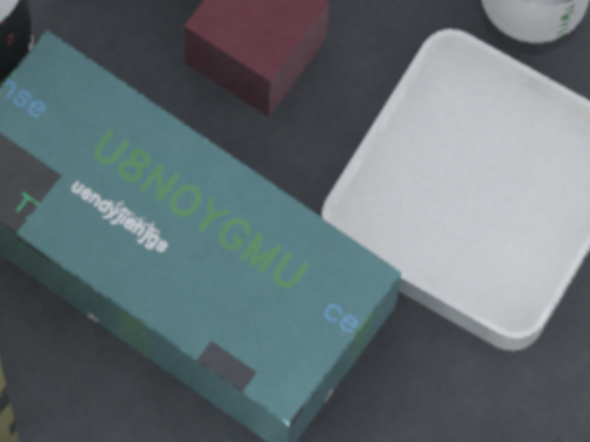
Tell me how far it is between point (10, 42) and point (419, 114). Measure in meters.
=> 0.18 m
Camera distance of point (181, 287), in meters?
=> 1.22 m
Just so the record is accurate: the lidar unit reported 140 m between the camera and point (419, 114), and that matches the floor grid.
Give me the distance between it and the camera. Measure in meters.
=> About 1.3 m, going by the photo. Is 140 m a typo?
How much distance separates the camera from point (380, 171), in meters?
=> 1.29 m
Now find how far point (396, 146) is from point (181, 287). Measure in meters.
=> 0.13 m
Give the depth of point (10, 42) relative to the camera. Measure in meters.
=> 1.26 m
